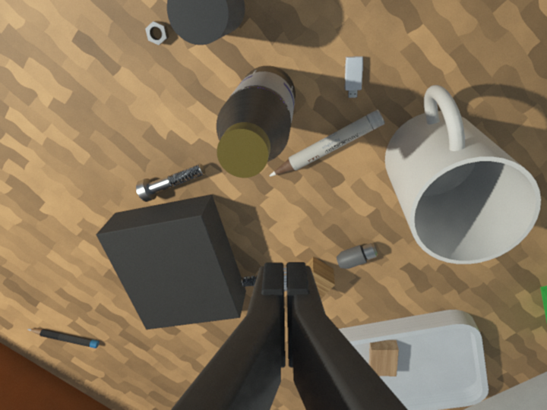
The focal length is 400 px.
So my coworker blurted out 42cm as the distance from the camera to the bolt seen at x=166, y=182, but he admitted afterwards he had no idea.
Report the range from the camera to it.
I'd estimate 39.3cm.
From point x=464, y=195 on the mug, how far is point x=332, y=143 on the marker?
Looks like 13cm.
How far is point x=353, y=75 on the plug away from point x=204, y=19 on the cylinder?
Close to 13.6cm.
